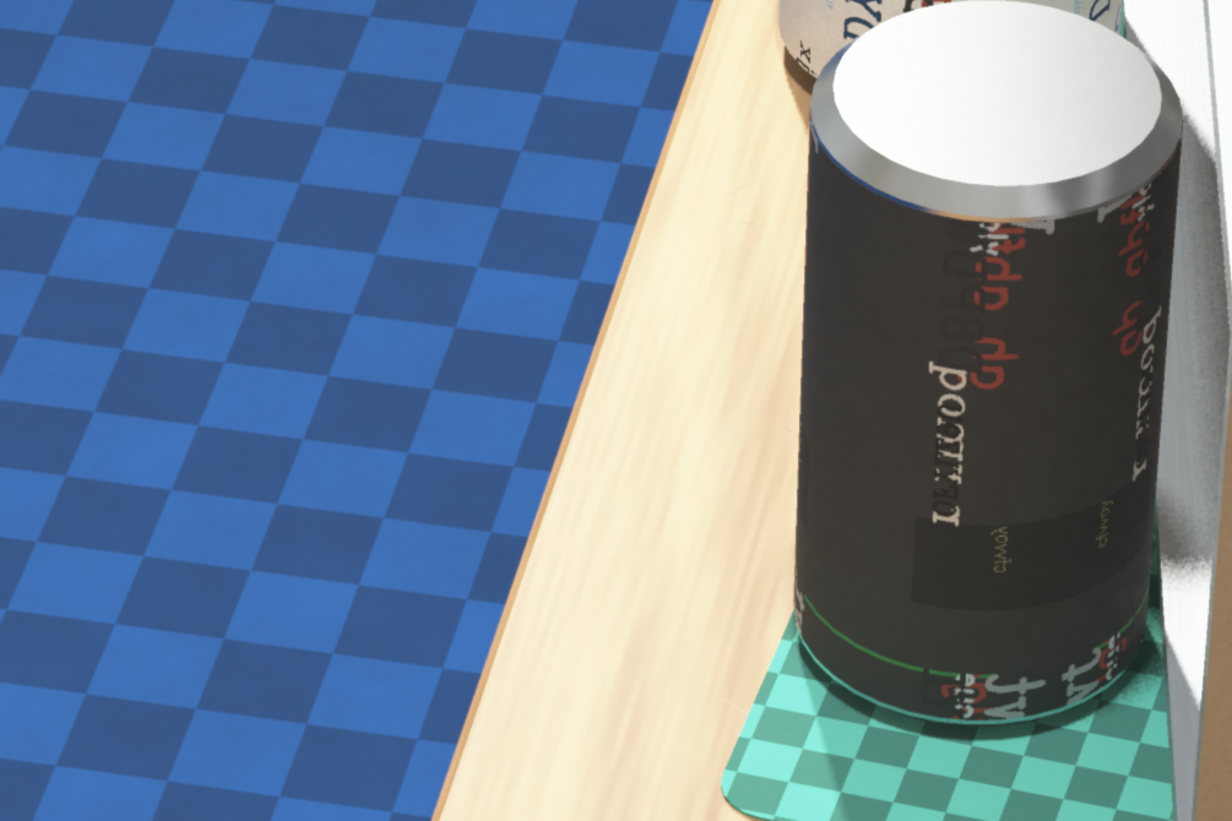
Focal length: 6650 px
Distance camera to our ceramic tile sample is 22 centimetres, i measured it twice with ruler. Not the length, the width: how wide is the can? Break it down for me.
Depth ≈ 119.5 cm
Edge pixels: (802, 357), (1164, 369)
Apparent size = √((1164 − 802)² + (369 − 357)²) = 362 px
True size = depth × apparent size / focal length = 119.5 × 362 / 6650 = 6.5 cm
